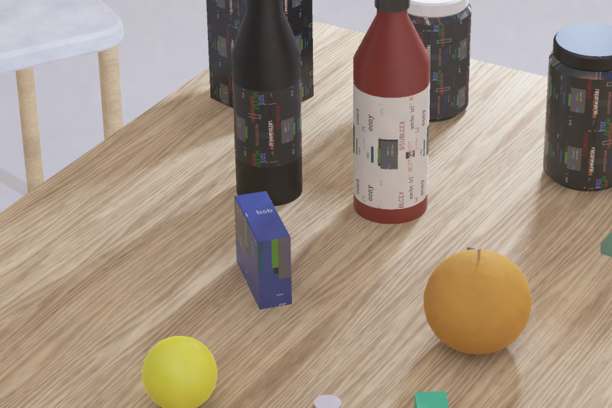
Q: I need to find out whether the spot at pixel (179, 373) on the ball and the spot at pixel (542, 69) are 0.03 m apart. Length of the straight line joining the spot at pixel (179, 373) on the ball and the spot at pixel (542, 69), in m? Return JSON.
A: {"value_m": 2.19}
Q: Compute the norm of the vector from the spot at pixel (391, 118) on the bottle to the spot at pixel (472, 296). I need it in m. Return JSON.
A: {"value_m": 0.23}
